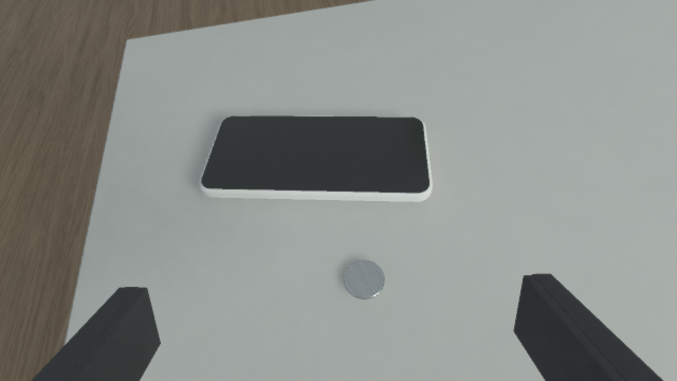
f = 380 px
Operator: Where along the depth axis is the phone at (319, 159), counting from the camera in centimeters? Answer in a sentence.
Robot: It's about 25 cm away.
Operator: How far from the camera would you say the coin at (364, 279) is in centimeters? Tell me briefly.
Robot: Close to 21 cm.
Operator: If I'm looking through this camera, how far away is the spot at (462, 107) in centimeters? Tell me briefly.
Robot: Roughly 29 cm.
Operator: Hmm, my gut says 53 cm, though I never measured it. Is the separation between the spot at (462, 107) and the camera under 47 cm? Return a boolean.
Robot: True
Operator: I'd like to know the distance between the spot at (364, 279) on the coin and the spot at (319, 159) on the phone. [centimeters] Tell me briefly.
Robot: Around 9 cm, point to point.
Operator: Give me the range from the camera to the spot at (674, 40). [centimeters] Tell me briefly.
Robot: Estimated at 33 cm.
